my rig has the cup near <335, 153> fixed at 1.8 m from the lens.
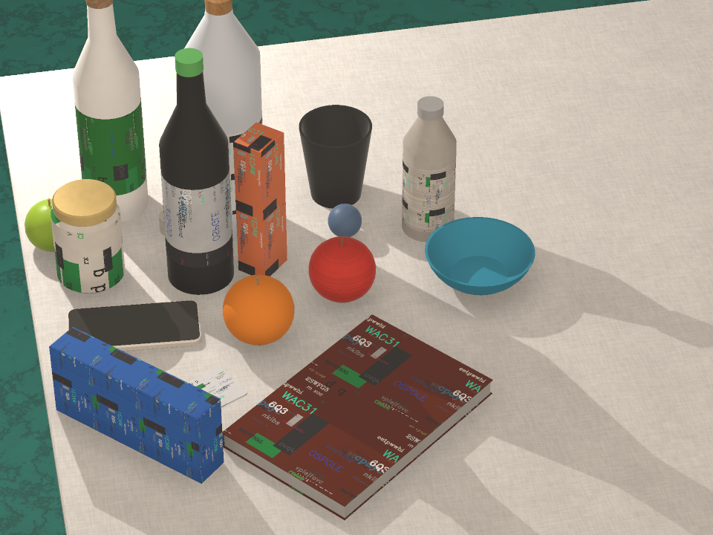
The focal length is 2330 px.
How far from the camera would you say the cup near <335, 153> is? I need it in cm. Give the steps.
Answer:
Depth ≈ 180.0 cm (from the question)
There's nothing to calculate: the depth is 180.0 cm.
